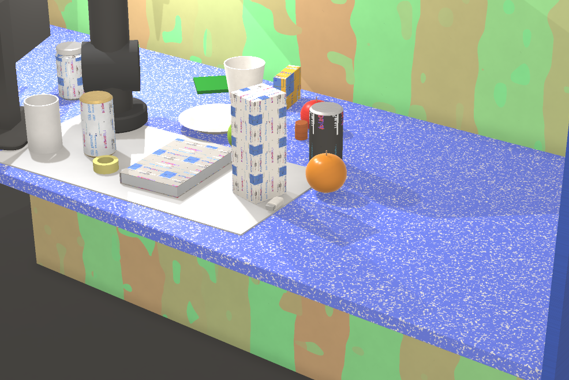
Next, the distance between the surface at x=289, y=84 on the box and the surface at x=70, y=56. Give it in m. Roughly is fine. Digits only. 0.5
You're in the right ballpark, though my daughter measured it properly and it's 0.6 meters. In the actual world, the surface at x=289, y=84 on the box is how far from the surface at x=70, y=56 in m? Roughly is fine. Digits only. 0.6
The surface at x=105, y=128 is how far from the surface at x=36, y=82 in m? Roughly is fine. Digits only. 0.6
